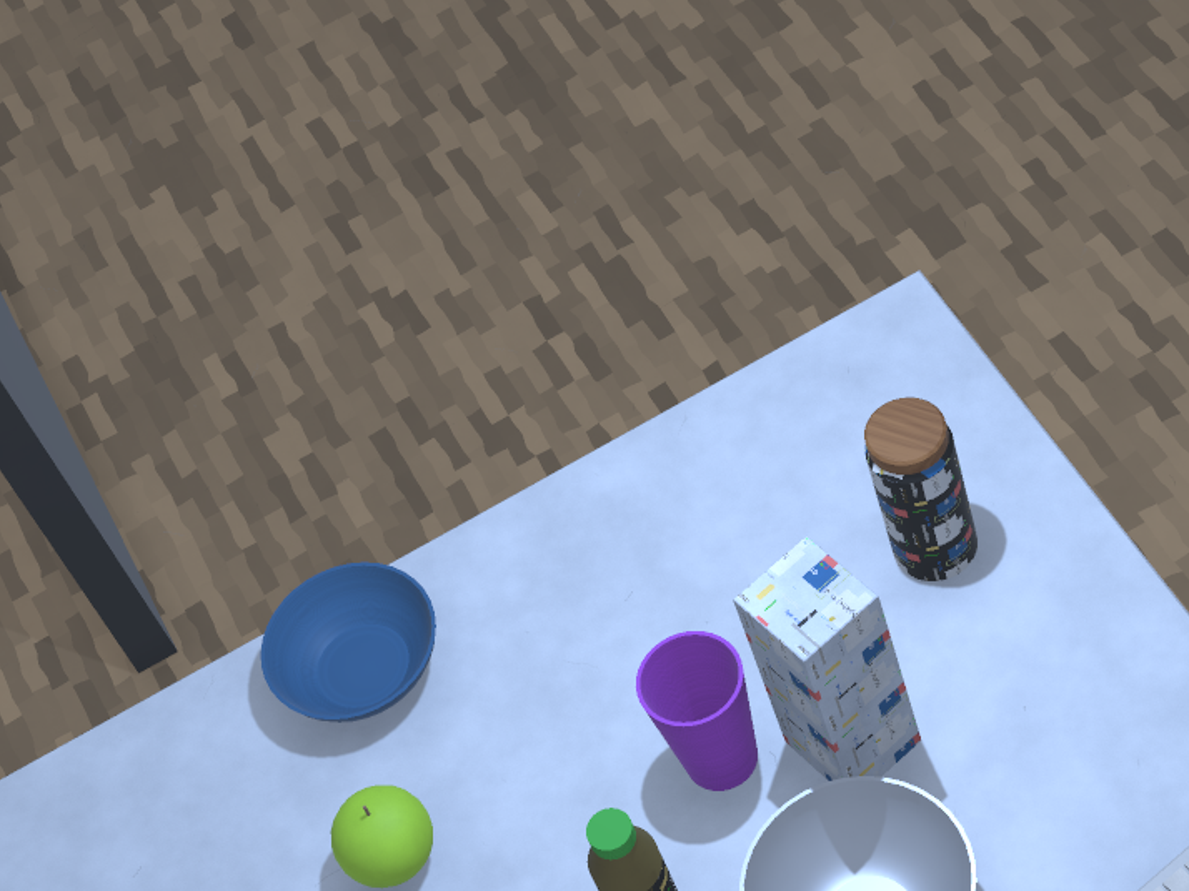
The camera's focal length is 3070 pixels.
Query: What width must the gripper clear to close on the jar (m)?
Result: About 0.06 m.
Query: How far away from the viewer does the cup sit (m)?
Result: 2.09 m or so.
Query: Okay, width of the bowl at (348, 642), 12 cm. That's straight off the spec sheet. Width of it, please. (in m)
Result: 0.12 m wide.
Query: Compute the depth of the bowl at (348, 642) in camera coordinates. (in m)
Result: It's 2.16 m away.
